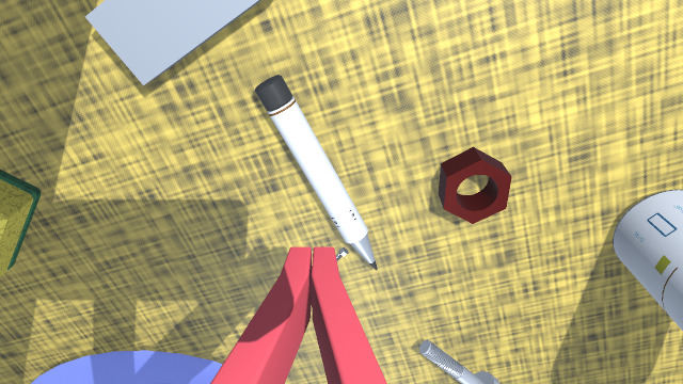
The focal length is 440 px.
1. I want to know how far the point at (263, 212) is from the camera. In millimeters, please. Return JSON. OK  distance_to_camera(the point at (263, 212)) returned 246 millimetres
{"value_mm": 246}
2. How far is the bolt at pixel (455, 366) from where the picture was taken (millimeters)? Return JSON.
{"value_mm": 281}
